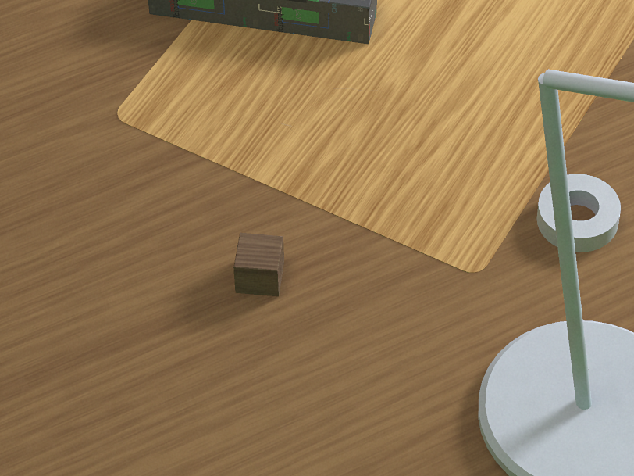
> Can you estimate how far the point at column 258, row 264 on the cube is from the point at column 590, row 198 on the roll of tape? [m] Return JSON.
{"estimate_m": 0.28}
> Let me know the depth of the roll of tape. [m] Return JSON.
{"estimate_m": 1.73}
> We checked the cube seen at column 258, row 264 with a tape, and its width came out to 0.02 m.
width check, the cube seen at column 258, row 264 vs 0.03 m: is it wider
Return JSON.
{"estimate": false}
